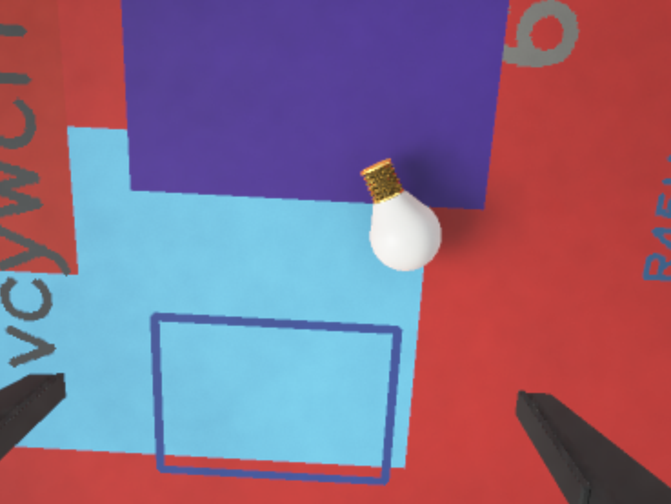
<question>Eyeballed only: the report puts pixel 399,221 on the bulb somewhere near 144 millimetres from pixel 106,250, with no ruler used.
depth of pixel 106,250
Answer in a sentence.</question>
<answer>Along the camera's viewing axis, pixel 106,250 is 226 millimetres out.</answer>
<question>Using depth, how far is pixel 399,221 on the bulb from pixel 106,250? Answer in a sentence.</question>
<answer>A straight line from pixel 399,221 on the bulb to pixel 106,250 would be 113 millimetres long.</answer>
